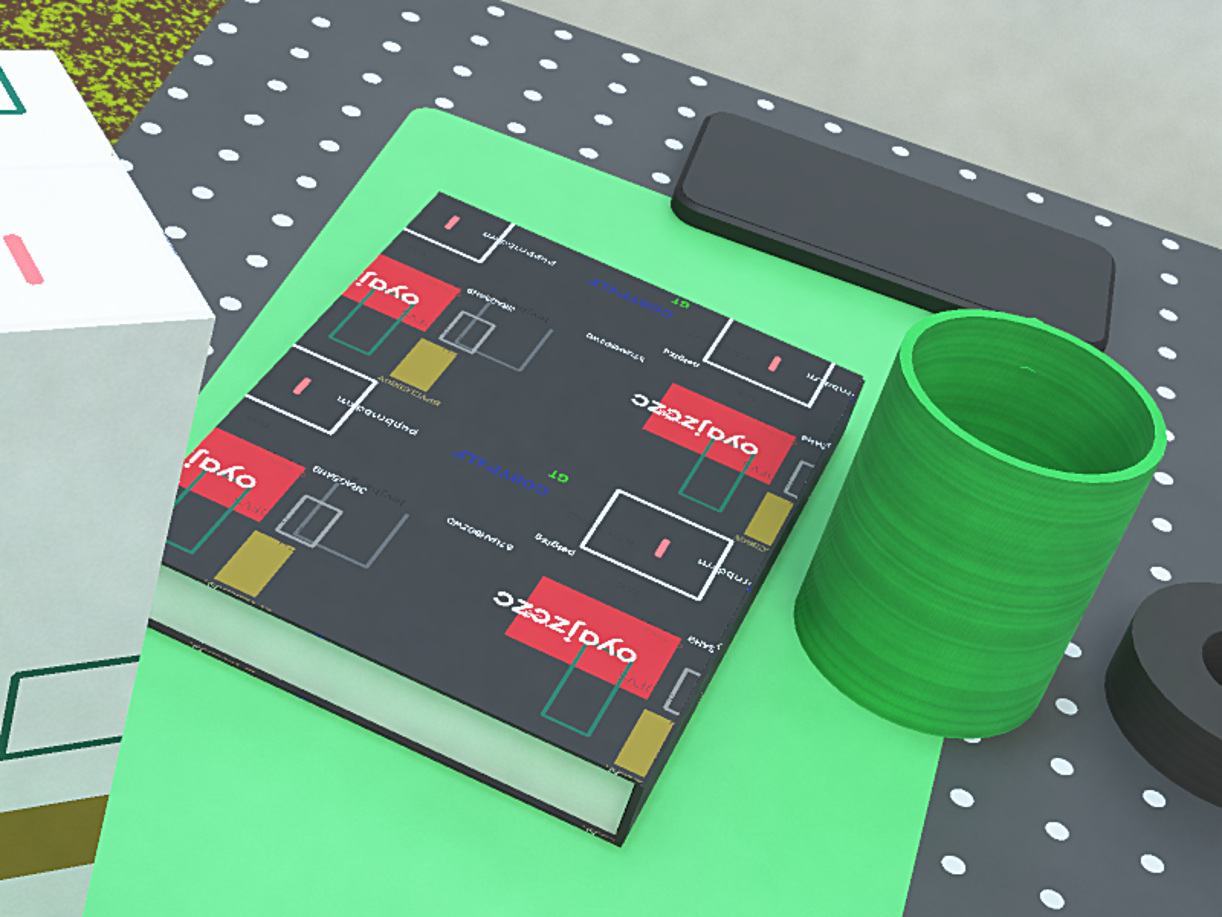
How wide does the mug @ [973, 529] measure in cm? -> 6.6
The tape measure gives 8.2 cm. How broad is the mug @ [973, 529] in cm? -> 8.2
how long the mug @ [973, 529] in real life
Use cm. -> 13.1
